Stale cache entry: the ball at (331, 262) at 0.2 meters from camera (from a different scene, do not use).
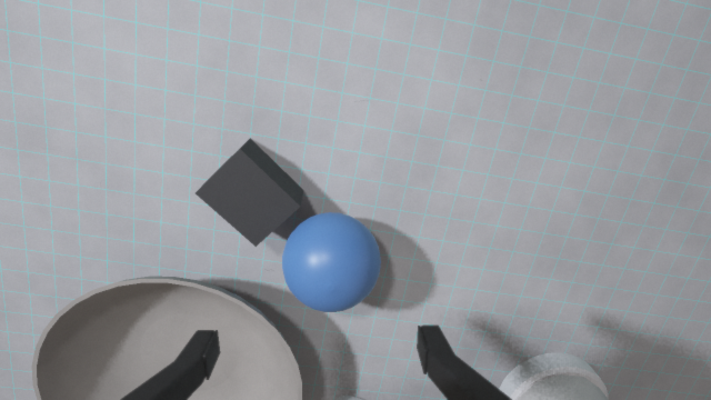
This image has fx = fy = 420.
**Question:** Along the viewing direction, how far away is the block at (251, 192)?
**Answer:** The distance from the camera to the block at (251, 192) is 0.266 meters.

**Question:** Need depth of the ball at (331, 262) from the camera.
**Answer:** The range from the camera to the ball at (331, 262) is 0.251 meters.

